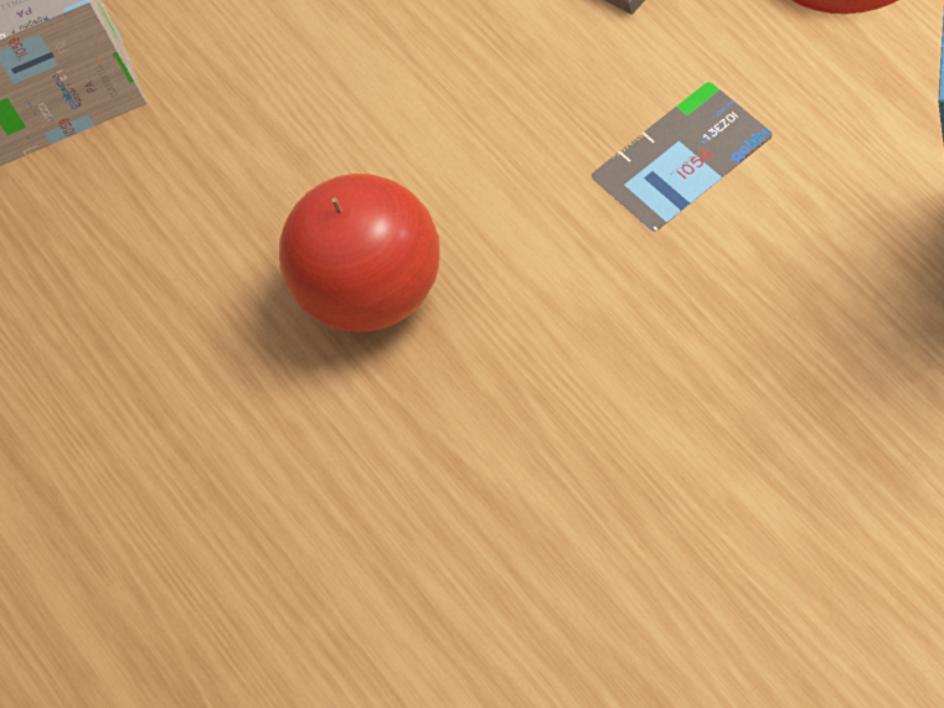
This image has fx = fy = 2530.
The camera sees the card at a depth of 1.35 metres.
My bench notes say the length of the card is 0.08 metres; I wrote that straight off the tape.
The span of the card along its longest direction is 0.08 metres.
